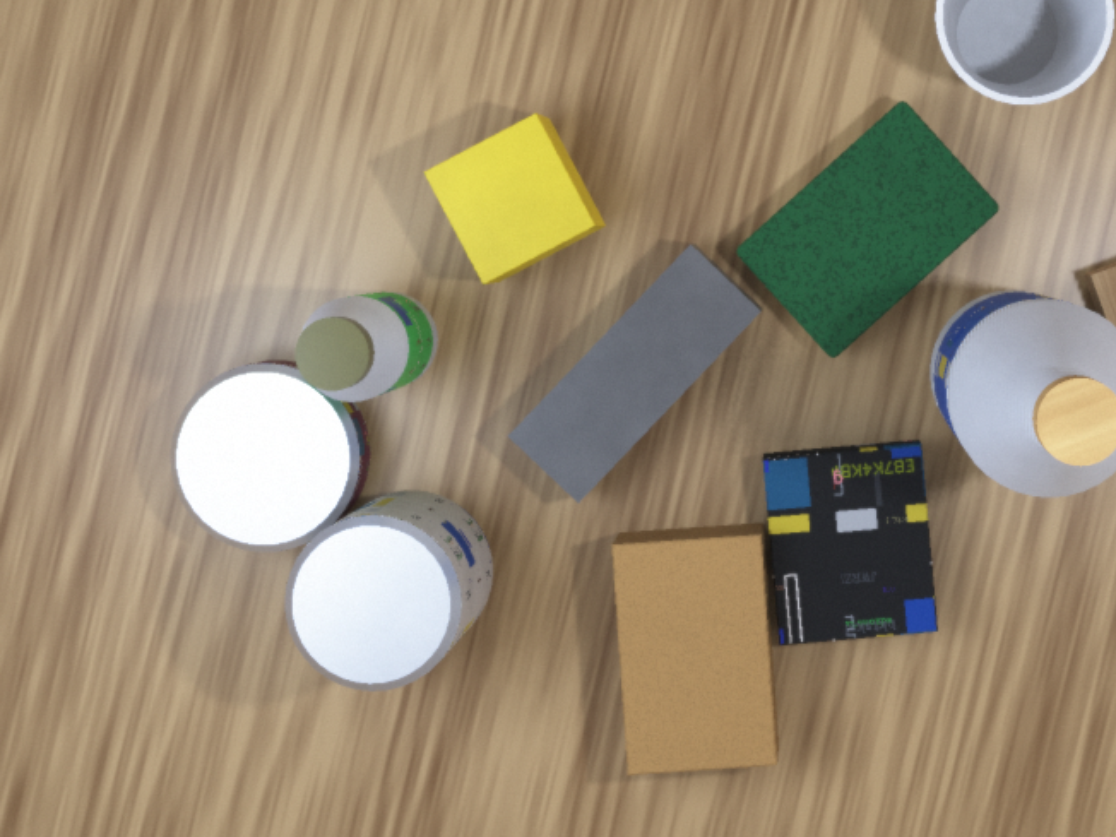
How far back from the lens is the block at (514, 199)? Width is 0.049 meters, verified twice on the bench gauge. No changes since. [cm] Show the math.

Physical size = 4.9 cm (from the question)
Opposite edges: (454, 230), (574, 167)
Apparent size = sqrt((574 - 454)**2 + (230 - 167)**2) = 136 px
Focal length ~ 2500 px
Depth = focal length * physical size / apparent size = 2500 * 4.9 / 136 = 90.1 cm
